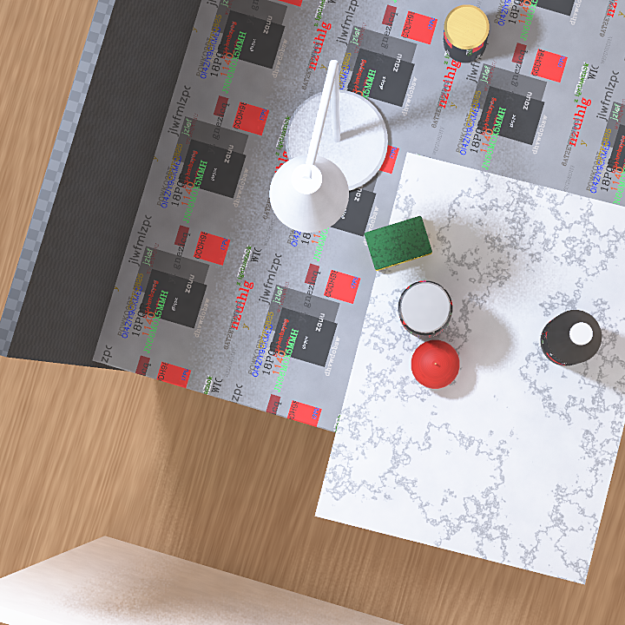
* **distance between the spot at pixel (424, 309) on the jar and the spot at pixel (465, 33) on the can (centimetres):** 41
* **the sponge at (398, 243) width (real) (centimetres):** 6
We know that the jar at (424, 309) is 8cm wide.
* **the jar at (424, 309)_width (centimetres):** 8
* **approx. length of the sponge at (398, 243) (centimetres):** 9
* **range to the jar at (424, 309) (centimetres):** 292
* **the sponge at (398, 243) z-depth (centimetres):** 305
